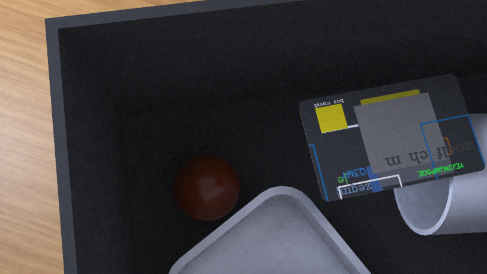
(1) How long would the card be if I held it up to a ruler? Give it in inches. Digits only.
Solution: 3.4
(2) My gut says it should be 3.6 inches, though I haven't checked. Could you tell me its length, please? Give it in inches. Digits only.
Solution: 3.4
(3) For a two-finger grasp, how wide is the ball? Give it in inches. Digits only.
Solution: 1.6
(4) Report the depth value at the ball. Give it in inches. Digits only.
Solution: 15.7
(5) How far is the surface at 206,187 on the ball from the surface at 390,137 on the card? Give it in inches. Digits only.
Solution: 4.8
